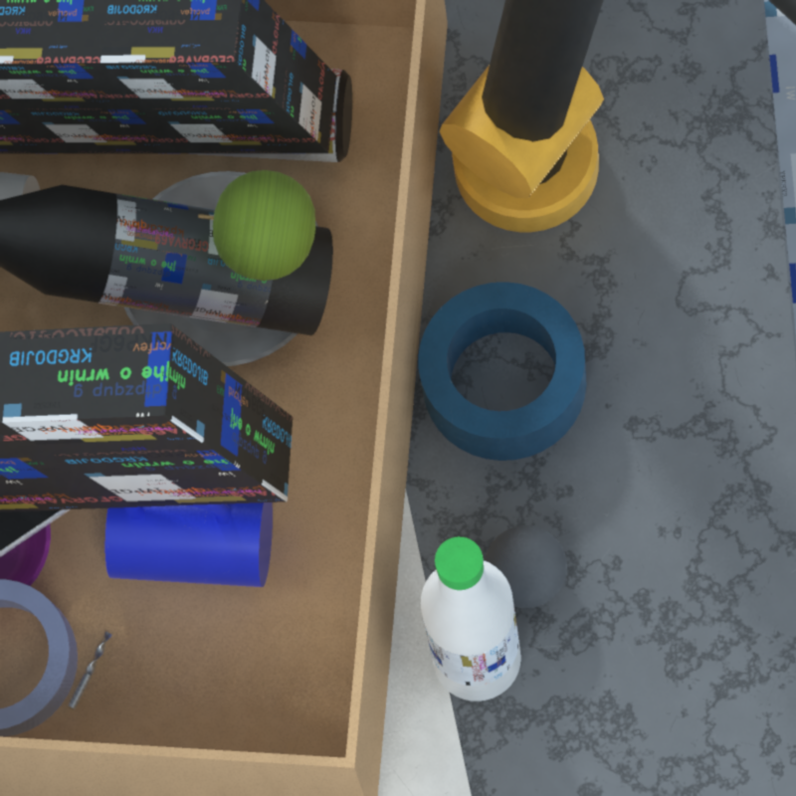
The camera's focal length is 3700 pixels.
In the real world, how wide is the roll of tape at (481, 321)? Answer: 0.11 metres
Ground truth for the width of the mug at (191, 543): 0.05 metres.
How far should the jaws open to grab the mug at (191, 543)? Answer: 0.05 metres
